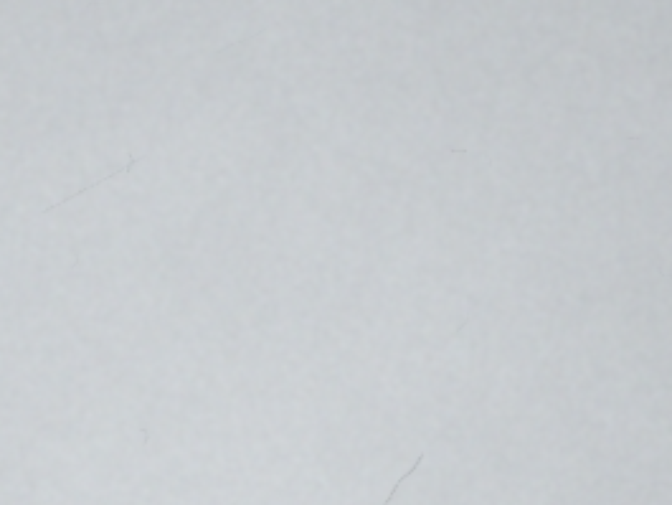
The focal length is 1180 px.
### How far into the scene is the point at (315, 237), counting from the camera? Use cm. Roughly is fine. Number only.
32

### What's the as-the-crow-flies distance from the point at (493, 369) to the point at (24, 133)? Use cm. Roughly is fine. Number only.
16

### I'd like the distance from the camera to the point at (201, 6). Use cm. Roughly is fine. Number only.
37

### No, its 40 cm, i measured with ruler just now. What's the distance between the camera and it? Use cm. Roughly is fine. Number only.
40

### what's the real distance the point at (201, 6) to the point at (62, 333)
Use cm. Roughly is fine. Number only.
12

